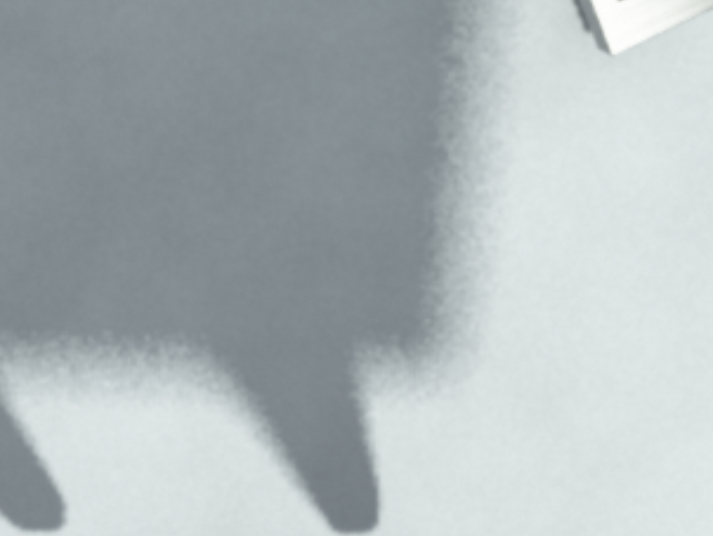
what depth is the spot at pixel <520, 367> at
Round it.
approx. 16 centimetres
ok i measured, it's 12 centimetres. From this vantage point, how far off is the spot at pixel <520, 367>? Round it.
12 centimetres
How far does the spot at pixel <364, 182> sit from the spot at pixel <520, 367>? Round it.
approx. 2 centimetres
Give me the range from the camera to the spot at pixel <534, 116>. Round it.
approx. 11 centimetres
